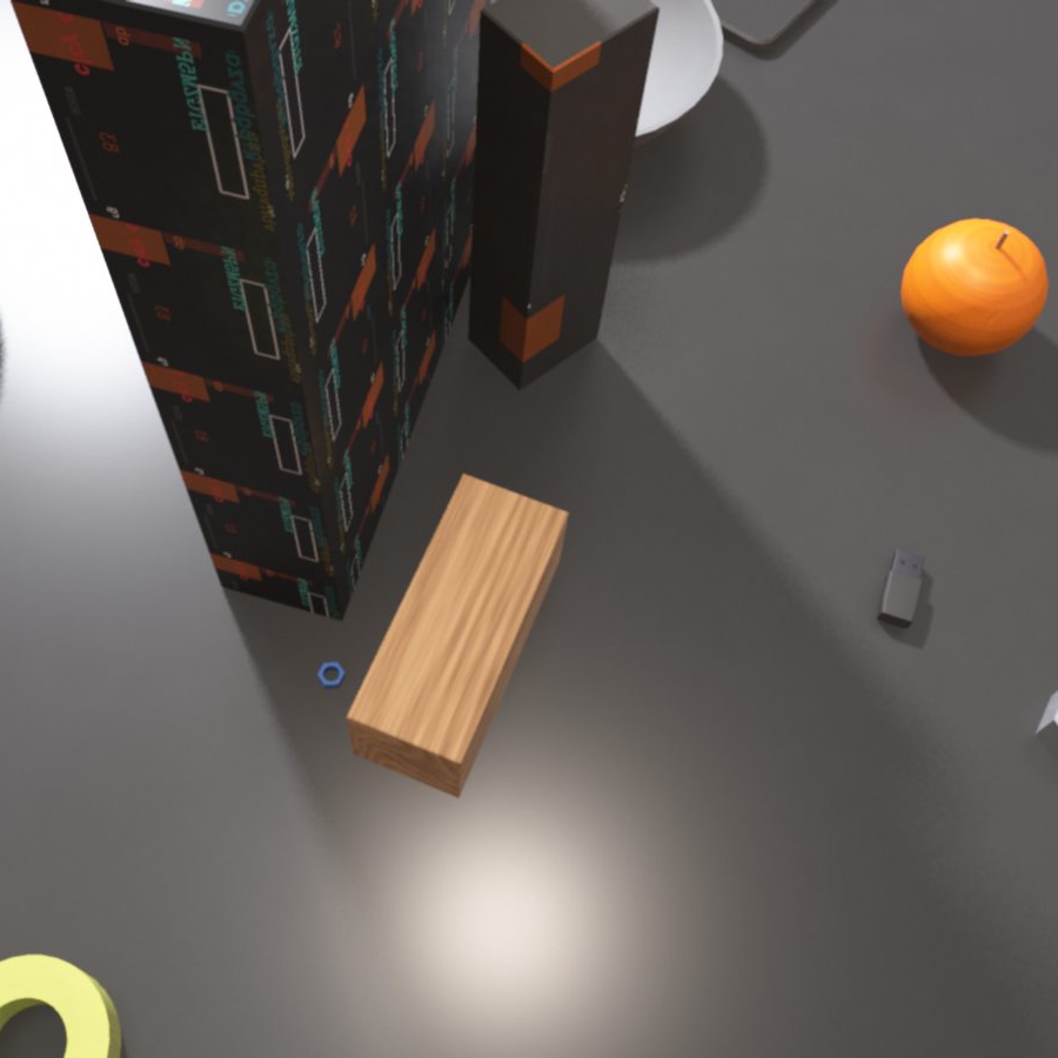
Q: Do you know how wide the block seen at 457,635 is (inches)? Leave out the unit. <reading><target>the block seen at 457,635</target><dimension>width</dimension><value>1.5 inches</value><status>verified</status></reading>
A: 1.5
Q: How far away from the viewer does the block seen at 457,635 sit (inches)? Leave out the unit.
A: 14.9
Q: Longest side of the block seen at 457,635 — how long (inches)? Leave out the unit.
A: 3.7
